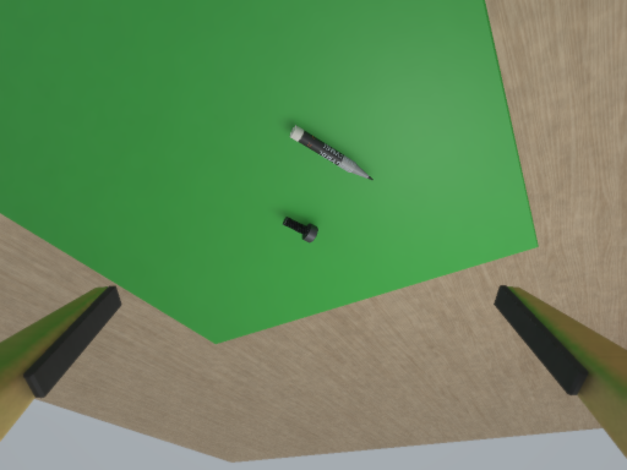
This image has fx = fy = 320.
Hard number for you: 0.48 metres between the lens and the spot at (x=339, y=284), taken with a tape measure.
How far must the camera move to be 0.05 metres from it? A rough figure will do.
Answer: 0.43 metres
